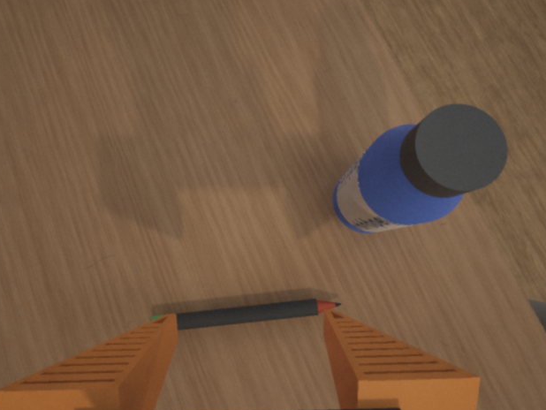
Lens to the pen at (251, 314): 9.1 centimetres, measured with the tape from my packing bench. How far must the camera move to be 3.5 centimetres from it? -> 5.6 centimetres.
